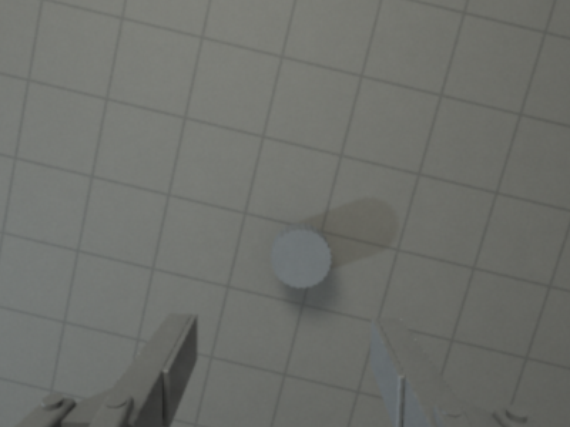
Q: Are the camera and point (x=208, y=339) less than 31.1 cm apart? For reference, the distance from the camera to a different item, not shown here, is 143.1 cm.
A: yes
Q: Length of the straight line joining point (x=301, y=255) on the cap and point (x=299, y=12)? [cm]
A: Roughly 13.4 cm.
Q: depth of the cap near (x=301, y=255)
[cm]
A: Maybe 24.1 cm.
